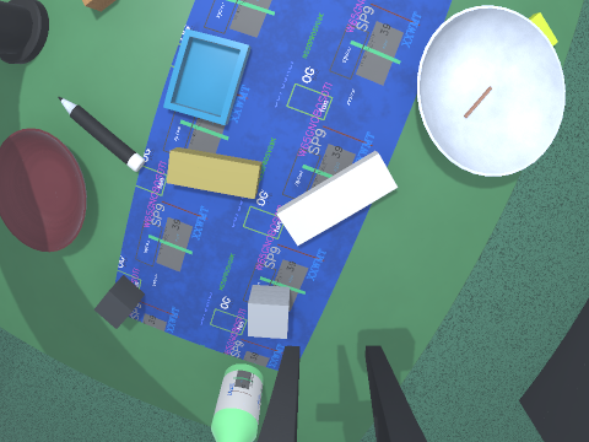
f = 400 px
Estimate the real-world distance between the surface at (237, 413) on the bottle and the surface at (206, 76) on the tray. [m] 0.398
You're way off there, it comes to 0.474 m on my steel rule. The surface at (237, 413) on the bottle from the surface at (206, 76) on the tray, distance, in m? 0.474
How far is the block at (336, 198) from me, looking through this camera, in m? 0.519
